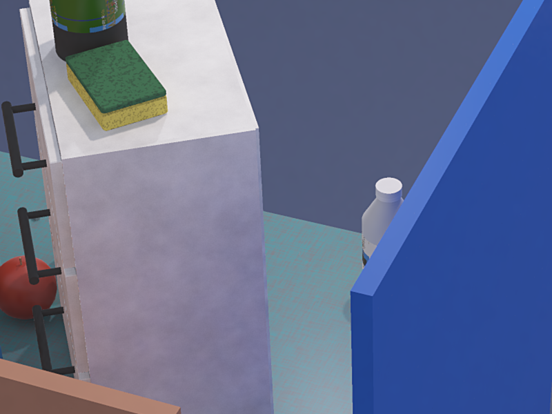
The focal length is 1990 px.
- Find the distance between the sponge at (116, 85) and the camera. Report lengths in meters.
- 1.94 m
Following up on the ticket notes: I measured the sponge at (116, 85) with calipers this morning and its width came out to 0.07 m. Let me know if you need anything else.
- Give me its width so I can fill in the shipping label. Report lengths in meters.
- 0.07 m
